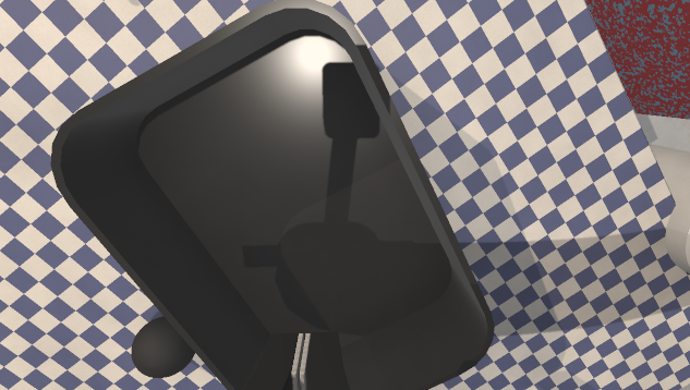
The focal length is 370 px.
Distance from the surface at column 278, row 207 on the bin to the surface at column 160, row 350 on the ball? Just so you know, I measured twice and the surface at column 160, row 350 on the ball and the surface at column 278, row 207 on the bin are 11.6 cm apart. 11.6 cm
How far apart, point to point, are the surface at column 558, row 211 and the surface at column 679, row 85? around 53.1 cm
